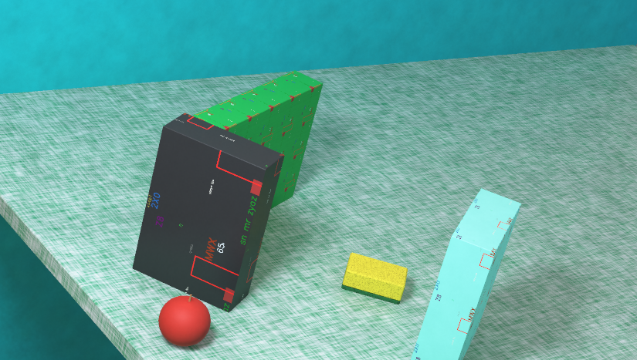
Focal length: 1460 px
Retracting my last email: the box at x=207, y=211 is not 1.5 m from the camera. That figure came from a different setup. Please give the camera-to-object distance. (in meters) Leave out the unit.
2

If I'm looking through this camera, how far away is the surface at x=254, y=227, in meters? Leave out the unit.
2

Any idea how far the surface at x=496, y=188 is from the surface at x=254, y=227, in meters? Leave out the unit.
0.7

